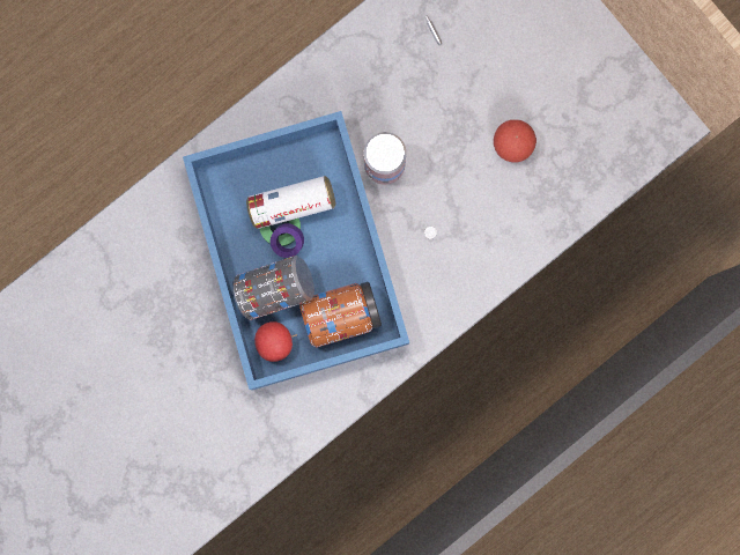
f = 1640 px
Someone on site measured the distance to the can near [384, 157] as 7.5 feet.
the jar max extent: 0.3 feet.
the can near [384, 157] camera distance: 7.5 feet.
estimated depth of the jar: 7.6 feet.
